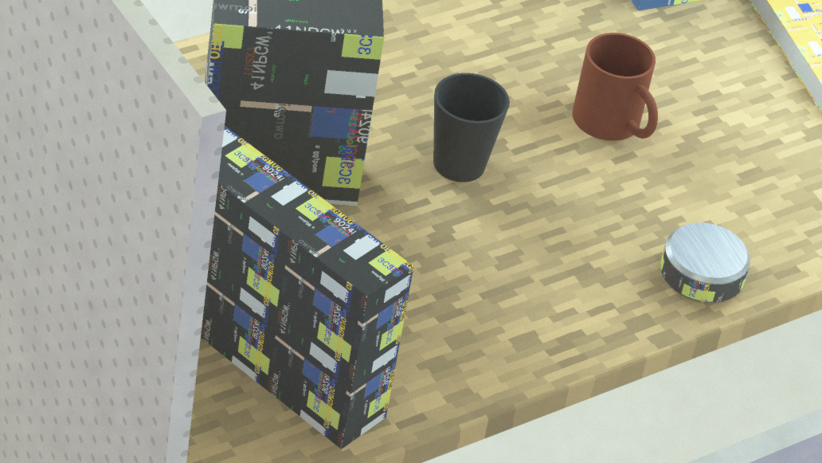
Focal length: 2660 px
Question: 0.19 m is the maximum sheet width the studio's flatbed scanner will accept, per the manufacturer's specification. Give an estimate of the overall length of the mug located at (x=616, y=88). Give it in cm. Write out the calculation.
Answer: Depth ~ 275.5 cm
Opposite edges: (614, 33), (614, 140)
Size in the image = 140 - 33 = 107 px
Actual size = depth * size in the image / focal length = 275.5 * 107 / 2660 = 11.1 cm
